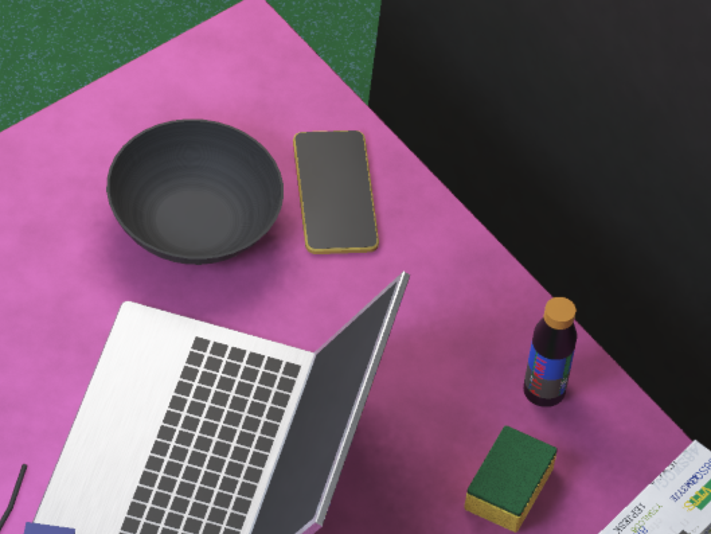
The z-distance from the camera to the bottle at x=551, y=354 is 12.9 feet.
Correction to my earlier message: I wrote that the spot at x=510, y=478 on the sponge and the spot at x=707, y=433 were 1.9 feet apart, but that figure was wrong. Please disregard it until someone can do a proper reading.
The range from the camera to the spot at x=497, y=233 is 15 feet.
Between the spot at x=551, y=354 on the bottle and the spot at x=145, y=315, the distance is 1.4 feet.
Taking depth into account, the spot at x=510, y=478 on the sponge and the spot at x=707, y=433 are 1.7 feet apart.
